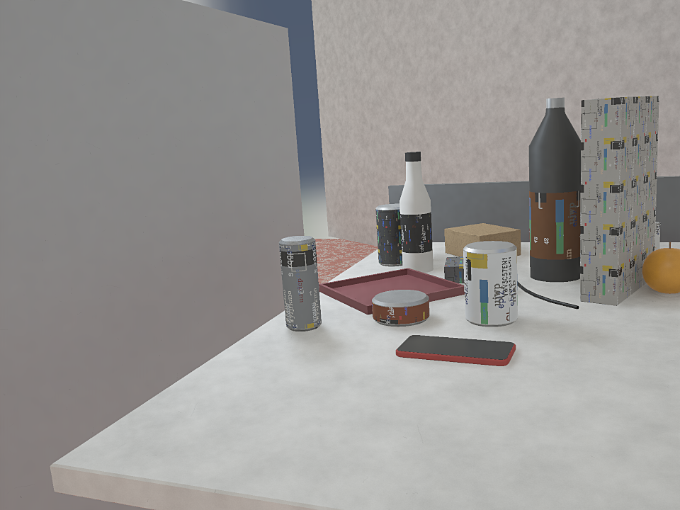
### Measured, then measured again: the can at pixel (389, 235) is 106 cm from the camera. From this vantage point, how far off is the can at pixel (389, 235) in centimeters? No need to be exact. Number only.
106

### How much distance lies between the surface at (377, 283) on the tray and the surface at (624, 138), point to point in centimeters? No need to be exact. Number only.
39

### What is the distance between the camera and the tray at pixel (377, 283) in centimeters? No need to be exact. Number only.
96

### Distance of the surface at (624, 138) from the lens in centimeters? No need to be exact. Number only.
75

